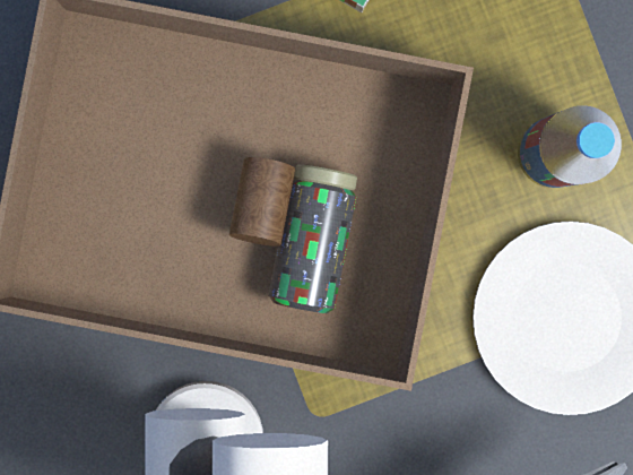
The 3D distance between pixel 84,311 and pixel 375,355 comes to 0.3 m.
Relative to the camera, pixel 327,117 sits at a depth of 1.5 m.
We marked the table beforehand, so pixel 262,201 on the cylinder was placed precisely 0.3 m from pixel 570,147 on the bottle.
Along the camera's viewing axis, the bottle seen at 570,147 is 1.4 m out.
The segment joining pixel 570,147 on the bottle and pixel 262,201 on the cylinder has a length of 0.3 m.
